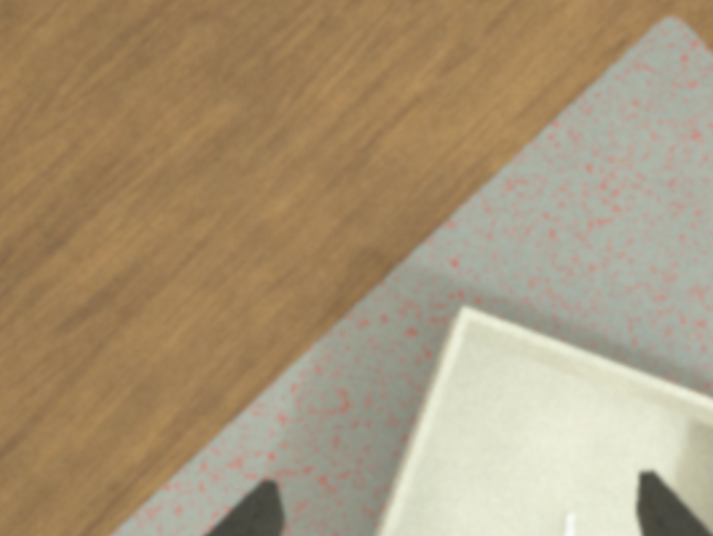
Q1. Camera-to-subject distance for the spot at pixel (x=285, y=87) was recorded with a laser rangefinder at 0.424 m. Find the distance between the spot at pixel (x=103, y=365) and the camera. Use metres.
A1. ~0.395 m

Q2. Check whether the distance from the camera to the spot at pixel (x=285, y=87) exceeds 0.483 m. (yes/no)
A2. No

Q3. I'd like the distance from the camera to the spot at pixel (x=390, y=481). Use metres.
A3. ~0.372 m

